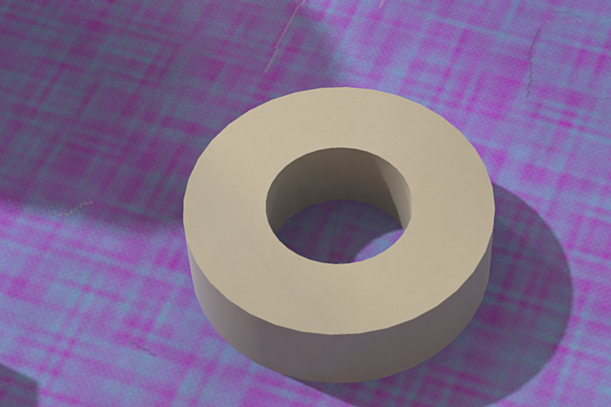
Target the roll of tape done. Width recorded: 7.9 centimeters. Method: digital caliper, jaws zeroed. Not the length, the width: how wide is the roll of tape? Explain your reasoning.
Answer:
True size = 7.9 cm (given)
Answer: 7.9 cm
